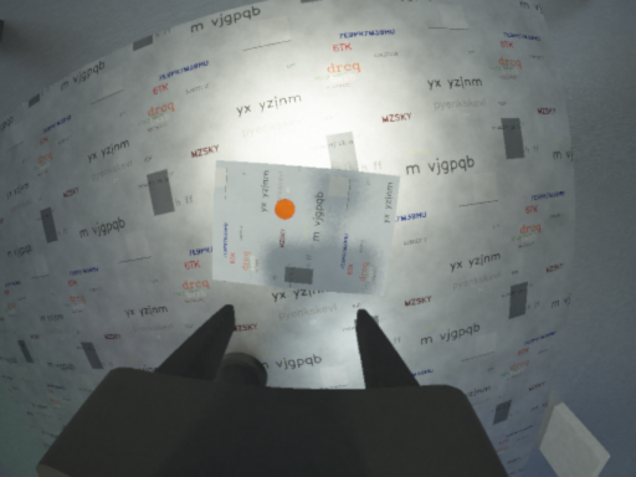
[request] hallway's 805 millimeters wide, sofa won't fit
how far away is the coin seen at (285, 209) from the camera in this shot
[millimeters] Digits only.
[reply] 384
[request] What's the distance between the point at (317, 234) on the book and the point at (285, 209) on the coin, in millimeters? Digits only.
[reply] 51
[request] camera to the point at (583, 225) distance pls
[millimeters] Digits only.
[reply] 1103
